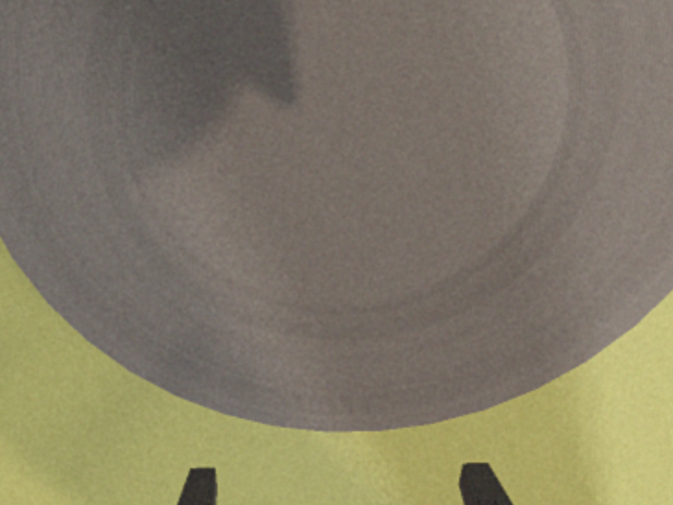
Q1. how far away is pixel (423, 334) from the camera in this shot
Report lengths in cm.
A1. 26.1 cm

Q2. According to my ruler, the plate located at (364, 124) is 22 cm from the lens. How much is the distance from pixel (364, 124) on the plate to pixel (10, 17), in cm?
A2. 10.3 cm

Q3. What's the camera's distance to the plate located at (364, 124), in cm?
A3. 22 cm

